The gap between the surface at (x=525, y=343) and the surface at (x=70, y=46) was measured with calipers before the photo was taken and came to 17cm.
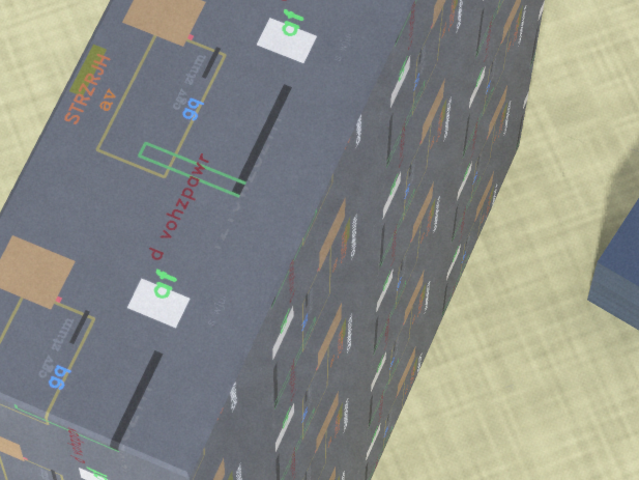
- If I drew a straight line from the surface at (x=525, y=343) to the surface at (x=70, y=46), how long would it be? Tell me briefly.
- It's 17cm.
